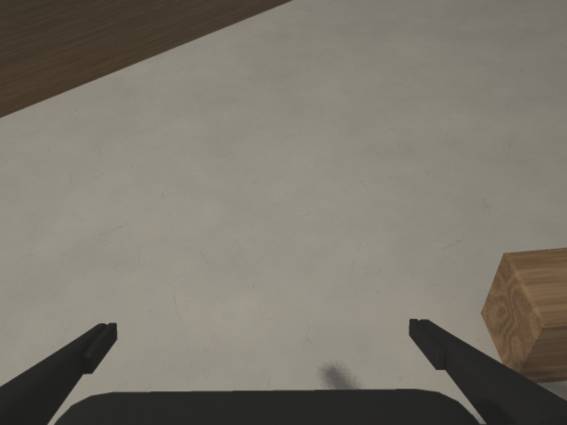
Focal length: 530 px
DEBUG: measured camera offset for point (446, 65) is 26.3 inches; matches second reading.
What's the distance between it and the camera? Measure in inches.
26.3
